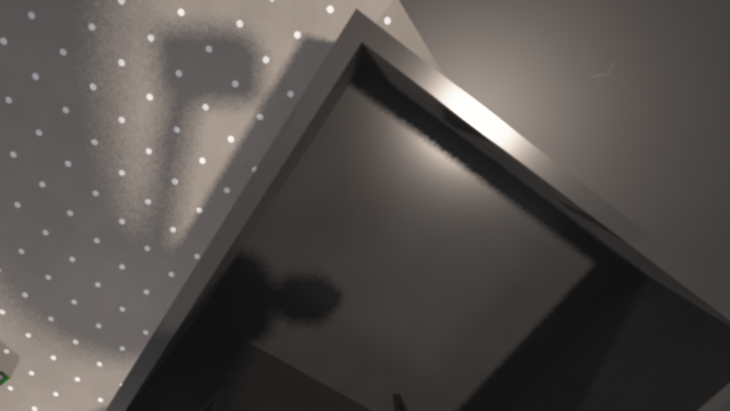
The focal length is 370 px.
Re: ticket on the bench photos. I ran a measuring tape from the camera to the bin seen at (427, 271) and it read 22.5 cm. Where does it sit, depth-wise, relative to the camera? 22.5 cm
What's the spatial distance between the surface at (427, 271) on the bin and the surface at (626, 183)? 12.6 cm
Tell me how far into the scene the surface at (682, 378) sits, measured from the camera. 16.5 cm
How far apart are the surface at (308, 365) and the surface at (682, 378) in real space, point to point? 19.8 cm
